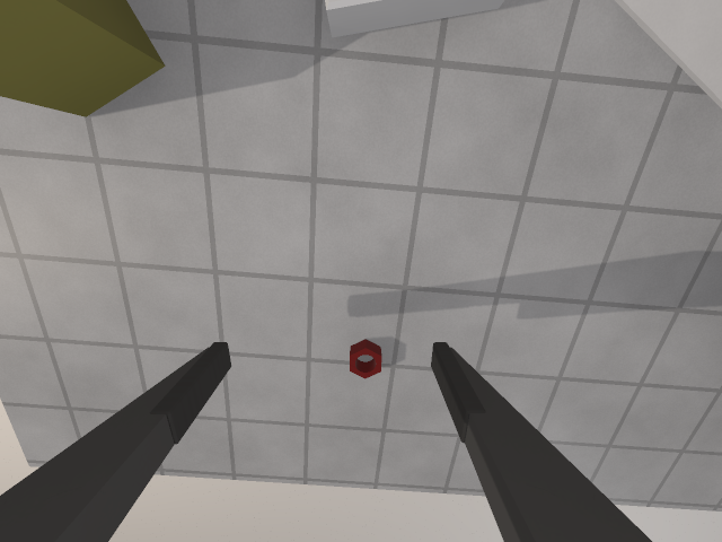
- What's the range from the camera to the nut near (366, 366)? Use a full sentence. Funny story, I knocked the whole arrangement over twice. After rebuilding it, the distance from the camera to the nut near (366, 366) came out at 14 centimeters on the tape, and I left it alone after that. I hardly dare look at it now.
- The camera sees the nut near (366, 366) at a depth of 14 centimeters.
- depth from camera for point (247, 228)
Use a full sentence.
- Point (247, 228) is at a depth of 12 centimeters.
